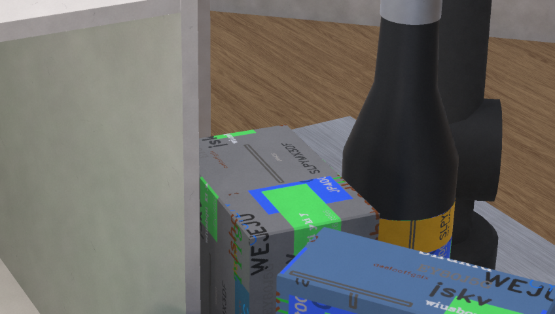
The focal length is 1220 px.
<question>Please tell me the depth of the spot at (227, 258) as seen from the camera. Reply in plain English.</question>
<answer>The depth is 51.7 cm.</answer>
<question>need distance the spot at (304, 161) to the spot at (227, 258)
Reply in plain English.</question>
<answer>About 6.2 cm, straight-line.</answer>
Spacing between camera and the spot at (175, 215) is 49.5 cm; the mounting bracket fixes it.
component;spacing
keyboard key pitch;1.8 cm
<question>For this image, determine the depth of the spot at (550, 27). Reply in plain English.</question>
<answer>368.9 cm.</answer>
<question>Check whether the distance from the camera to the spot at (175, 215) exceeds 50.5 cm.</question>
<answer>No.</answer>
